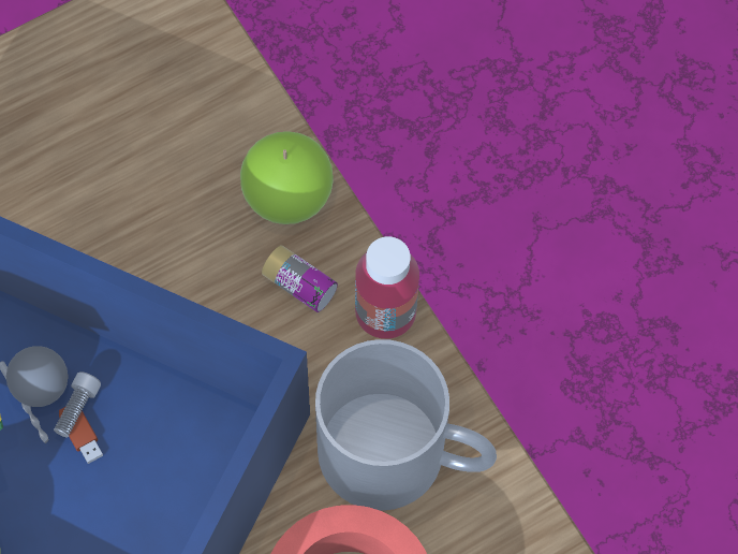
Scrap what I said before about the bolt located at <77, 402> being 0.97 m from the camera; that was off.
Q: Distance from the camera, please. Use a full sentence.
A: Seen from the camera, the bolt located at <77, 402> lies at a depth of 1.29 m.
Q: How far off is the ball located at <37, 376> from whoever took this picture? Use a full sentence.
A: The distance between the lens and the ball located at <37, 376> is 1.27 m.
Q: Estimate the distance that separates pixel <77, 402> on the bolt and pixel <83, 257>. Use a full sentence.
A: In the real scene, pixel <77, 402> on the bolt and pixel <83, 257> are separated by 0.12 m, point to point.
